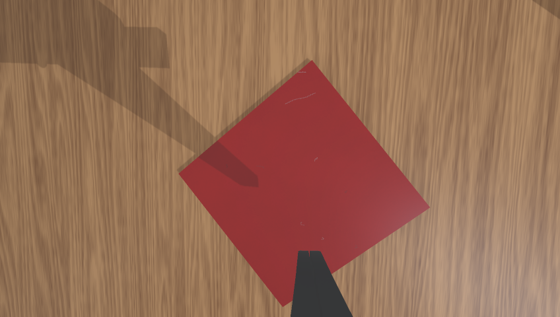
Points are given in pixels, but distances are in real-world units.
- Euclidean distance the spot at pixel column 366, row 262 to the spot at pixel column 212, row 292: 97 millimeters
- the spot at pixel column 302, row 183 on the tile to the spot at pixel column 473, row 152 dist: 92 millimeters
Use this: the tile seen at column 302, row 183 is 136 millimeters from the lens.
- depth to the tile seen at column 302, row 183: 136 millimeters
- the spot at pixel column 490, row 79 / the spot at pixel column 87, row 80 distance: 247 millimeters
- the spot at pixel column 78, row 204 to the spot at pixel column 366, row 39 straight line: 220 millimeters
